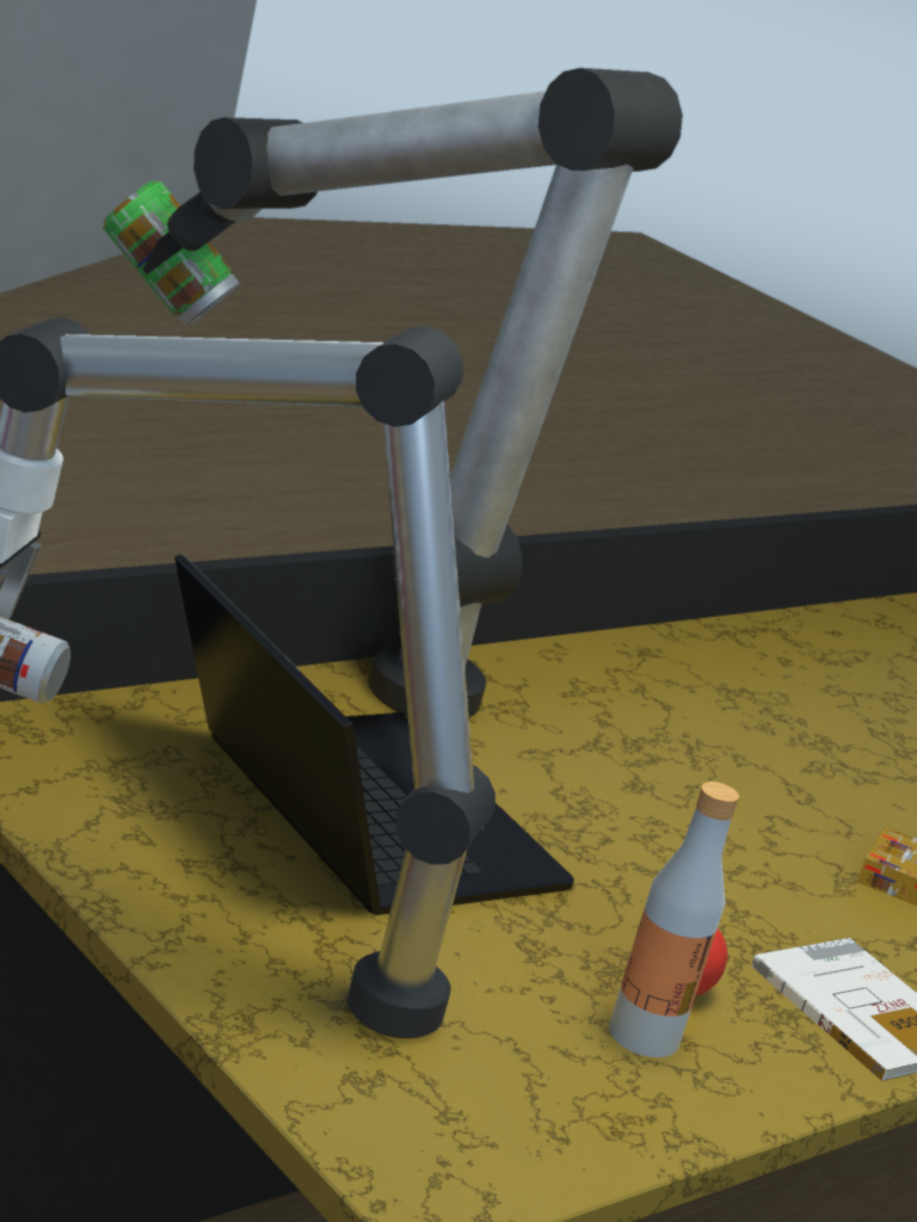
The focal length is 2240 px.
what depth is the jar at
Approximately 248 centimetres.
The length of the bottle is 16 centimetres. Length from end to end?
I'll go with the given 16 centimetres.
